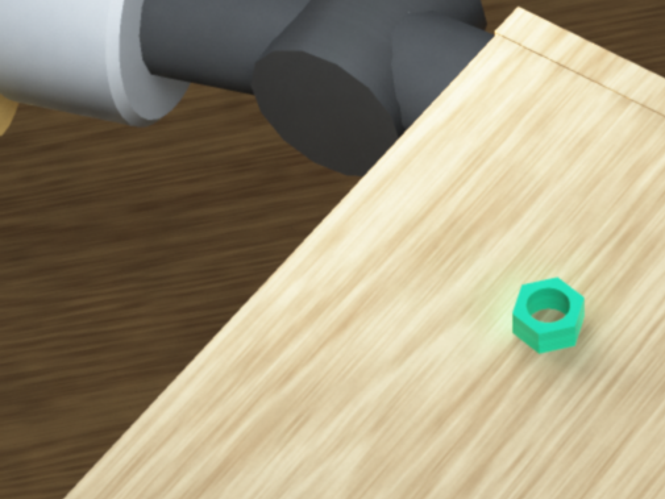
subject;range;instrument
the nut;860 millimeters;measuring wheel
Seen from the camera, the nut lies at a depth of 860 millimeters.
